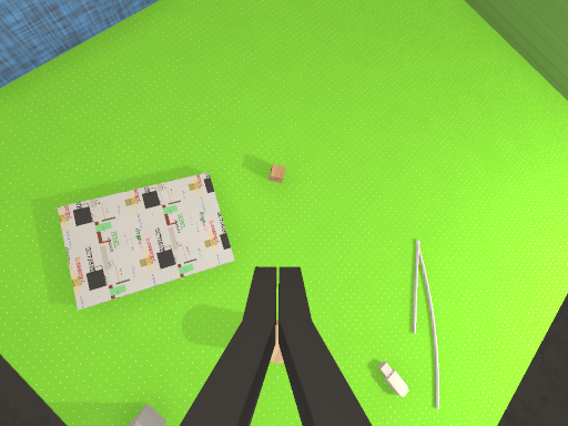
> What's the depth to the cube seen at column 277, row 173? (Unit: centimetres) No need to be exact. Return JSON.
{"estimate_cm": 47}
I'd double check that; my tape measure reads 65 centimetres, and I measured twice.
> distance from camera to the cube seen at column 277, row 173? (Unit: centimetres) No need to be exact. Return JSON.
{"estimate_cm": 65}
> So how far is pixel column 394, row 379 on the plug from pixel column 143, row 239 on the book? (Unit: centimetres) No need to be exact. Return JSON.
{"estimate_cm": 62}
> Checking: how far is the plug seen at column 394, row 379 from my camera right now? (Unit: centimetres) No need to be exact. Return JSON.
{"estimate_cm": 61}
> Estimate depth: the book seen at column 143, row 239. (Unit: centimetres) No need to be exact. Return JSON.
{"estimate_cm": 57}
